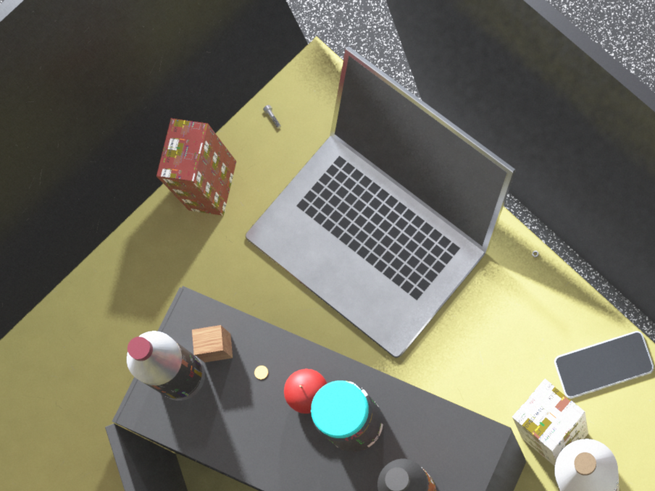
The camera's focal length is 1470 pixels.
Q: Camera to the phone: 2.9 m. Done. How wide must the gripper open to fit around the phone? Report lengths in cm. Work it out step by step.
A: Distance ≈ 290.0 cm, as given
Endpoints: (597, 343), (610, 385)
Size in pixels = √((610 - 597)² + (385 - 343)²) = 44 px
Real size = distance × size in pixels / focal length = 290.0 × 44 / 1470 = 8.7 cm
